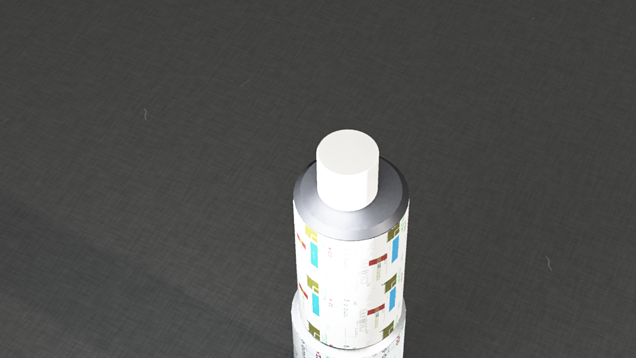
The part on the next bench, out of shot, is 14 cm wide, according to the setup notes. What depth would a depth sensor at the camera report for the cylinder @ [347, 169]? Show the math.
True span ~ 3.3 cm
Opposite edges: (317, 170), (377, 170)
Span in the image = 377 - 317 = 60 px
Focal length ~ 1220 px
Depth = focal length * true span / span in the image = 1220 * 3.3 / 60 = 67.1 cm
